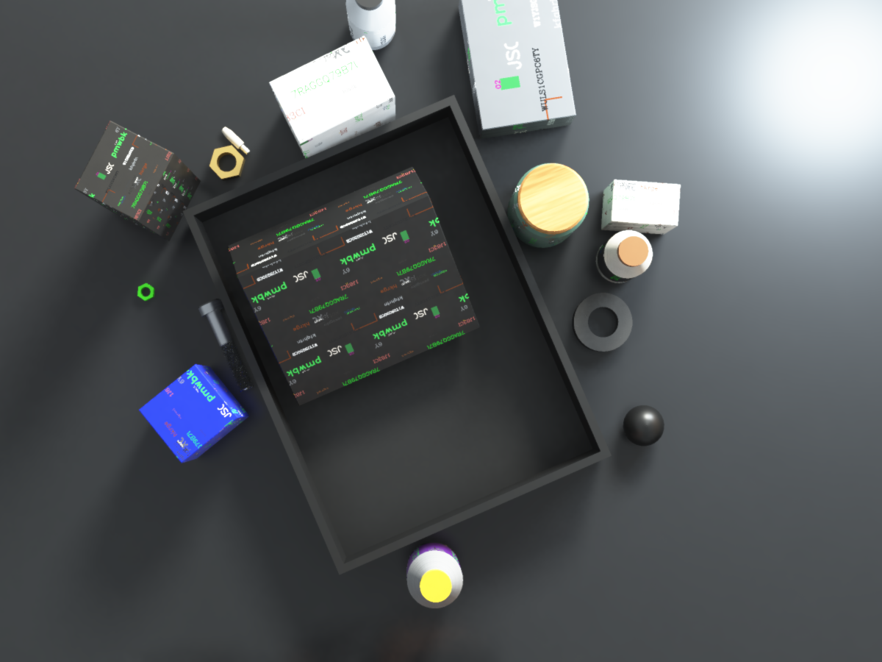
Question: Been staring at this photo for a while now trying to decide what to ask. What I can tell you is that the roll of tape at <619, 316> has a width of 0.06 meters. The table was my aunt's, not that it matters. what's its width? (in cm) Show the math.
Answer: Physical span ~ 6.0 cm, as given
So the width is 6.0 cm.
